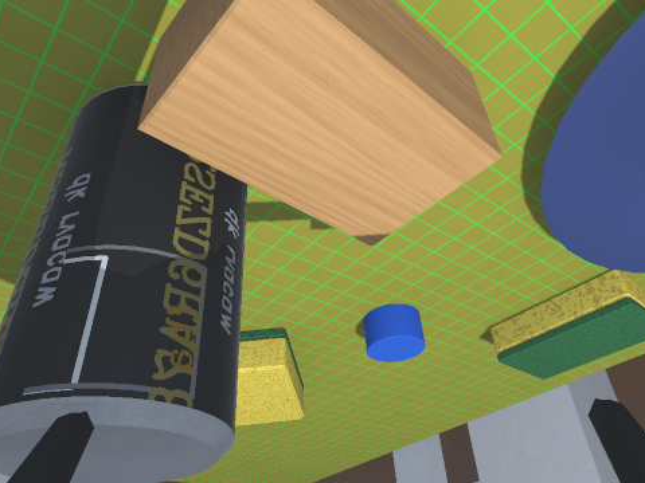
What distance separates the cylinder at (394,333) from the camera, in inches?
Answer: 12.4
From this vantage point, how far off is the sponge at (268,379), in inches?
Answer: 13.4
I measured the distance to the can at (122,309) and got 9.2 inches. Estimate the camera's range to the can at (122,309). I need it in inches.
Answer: 9.2
